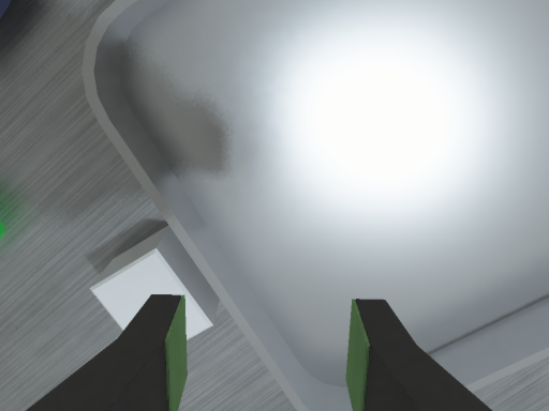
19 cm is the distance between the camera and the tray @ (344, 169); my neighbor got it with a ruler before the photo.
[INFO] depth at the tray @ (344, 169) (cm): 19
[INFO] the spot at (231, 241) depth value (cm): 20
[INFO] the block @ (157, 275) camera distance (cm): 17
